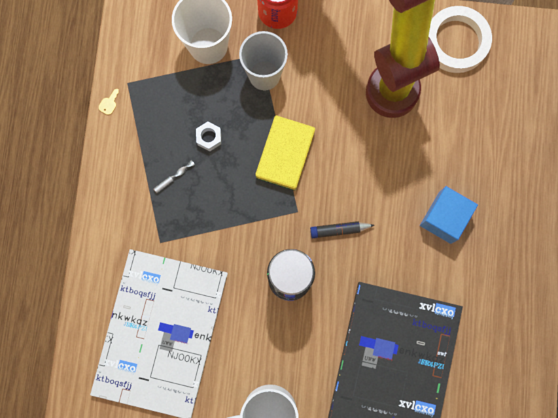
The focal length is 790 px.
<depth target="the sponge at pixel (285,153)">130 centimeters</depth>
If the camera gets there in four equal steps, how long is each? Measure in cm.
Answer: 32.5 centimeters.
